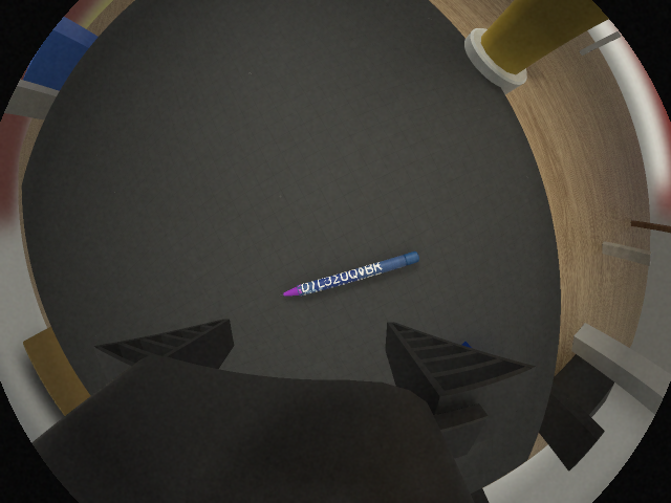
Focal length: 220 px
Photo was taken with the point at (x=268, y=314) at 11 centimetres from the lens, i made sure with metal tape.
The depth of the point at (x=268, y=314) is 11 centimetres.
